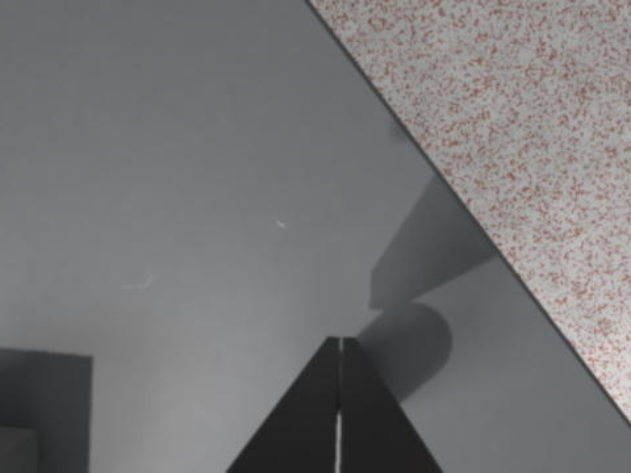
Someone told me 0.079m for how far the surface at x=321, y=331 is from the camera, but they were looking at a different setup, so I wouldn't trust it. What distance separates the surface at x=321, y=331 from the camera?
0.149m
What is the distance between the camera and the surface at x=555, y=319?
0.881m
